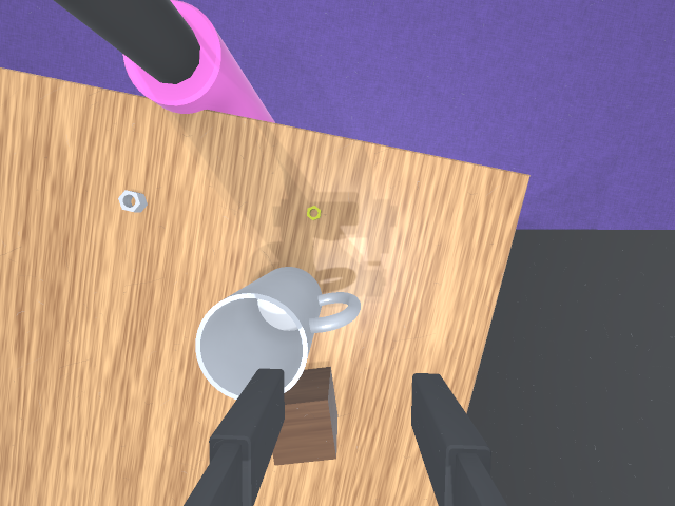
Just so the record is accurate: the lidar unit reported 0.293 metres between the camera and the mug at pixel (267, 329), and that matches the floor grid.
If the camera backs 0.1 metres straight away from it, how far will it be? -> 0.393 metres
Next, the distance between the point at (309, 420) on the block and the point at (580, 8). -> 1.669 metres
